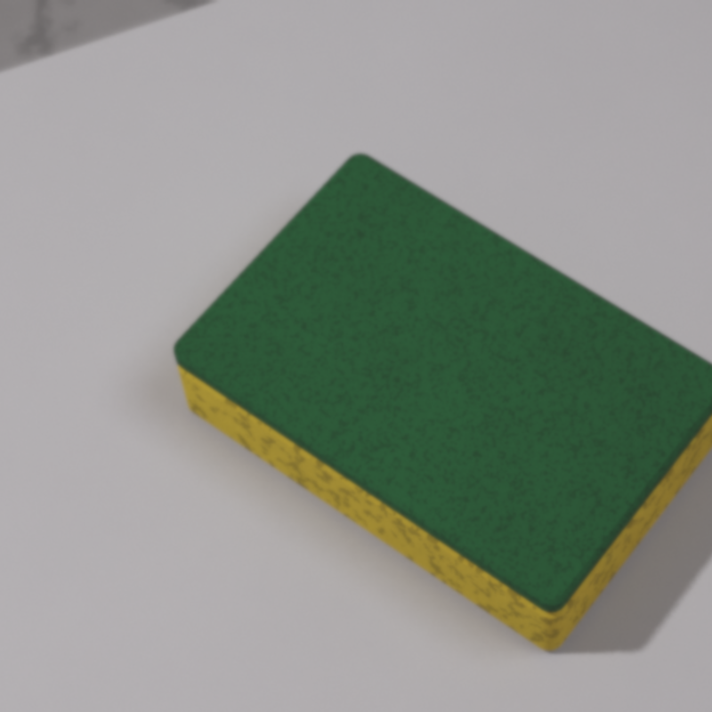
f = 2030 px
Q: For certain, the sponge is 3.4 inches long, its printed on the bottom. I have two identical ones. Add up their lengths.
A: 6.8 inches
